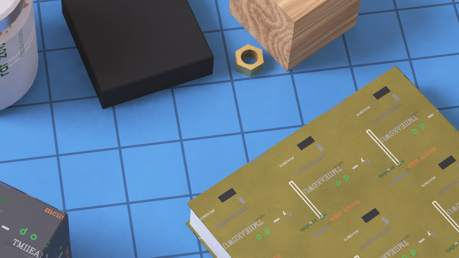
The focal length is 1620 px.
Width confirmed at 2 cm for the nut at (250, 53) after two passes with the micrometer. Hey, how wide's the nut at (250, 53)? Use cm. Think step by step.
Physical span = 2.0 cm (as stated)
There's nothing to calculate: the width is 2.0 cm.
